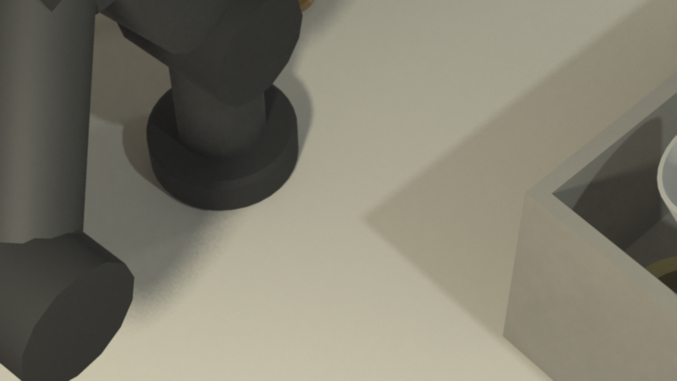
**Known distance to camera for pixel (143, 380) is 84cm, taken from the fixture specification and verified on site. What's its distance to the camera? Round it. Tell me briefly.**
The distance from the camera to pixel (143, 380) is 84cm.

